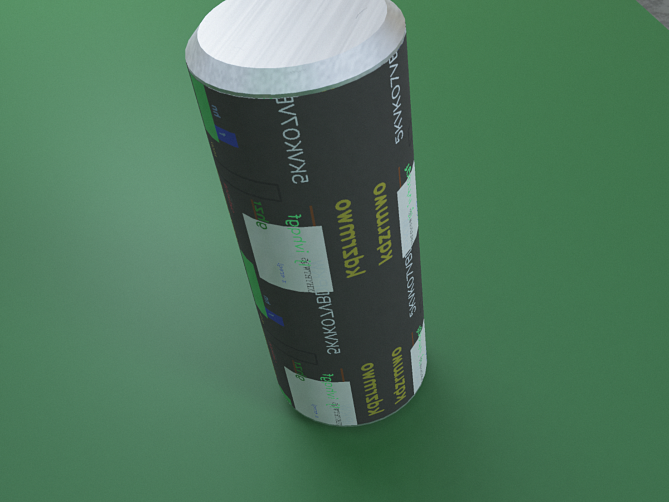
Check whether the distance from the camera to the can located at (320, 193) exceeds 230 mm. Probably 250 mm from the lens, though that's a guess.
no

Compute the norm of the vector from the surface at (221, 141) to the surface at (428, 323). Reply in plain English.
A string stretched from the surface at (221, 141) to the surface at (428, 323) would measure 129 mm.

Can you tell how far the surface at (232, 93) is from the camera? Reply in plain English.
The z-distance from the camera to the surface at (232, 93) is 164 mm.

